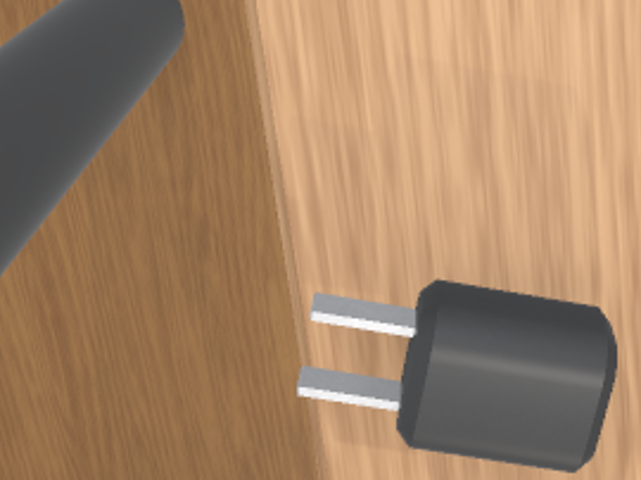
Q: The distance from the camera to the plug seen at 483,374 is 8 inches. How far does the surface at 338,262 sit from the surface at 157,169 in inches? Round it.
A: About 42 inches.
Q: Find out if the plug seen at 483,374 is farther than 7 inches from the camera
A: Yes.
